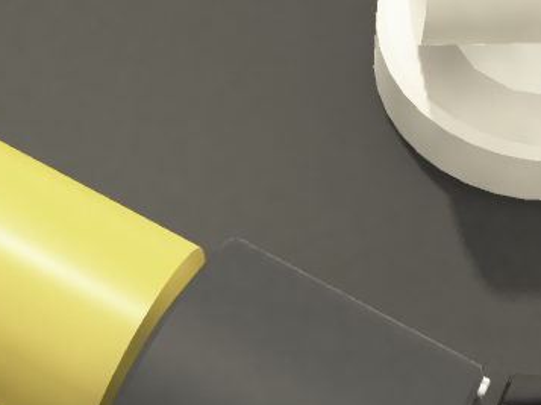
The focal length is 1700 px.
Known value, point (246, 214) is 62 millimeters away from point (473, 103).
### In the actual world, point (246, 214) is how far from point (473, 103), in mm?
The stated value is 62 millimeters.

